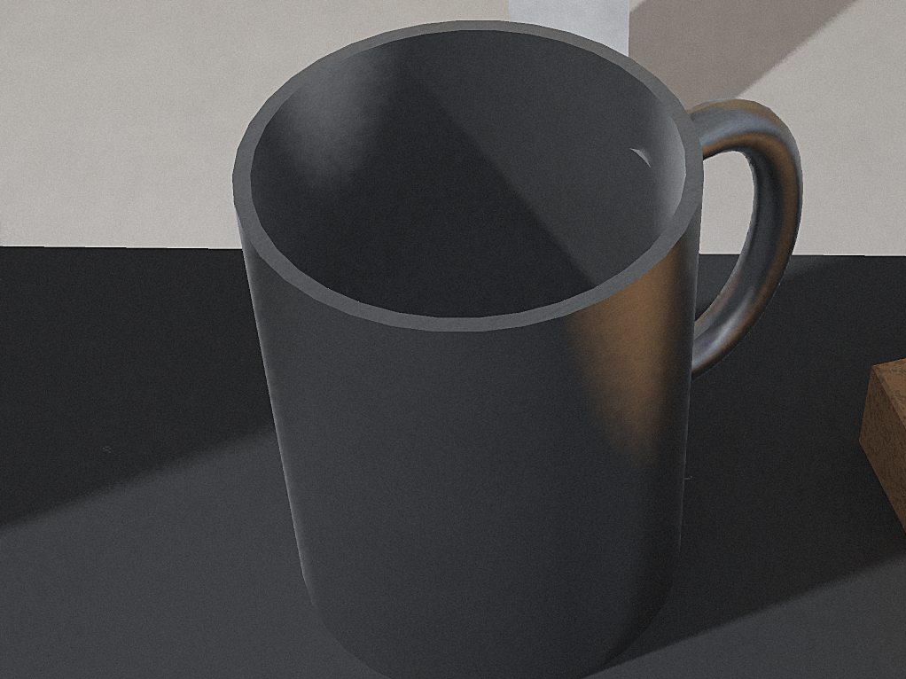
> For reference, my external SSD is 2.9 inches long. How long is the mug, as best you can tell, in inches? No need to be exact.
5
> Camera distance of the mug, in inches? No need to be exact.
12
